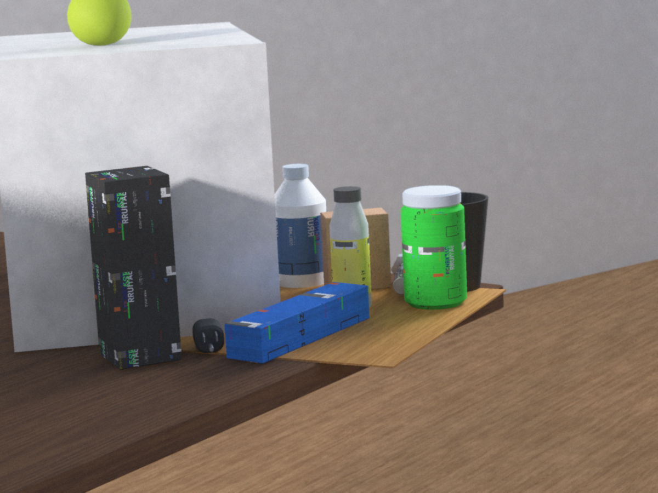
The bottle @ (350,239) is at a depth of 6.2 ft.
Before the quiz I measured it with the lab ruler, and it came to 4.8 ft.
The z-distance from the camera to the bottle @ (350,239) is 4.8 ft.
